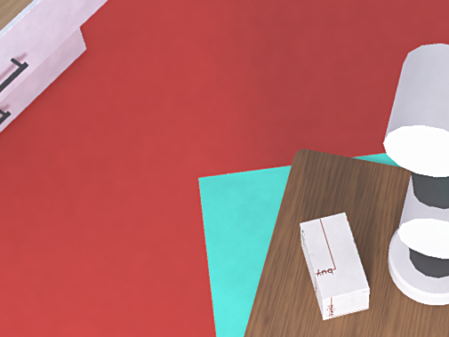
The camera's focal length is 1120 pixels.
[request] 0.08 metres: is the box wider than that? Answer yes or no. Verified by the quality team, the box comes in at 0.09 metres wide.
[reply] Yes.
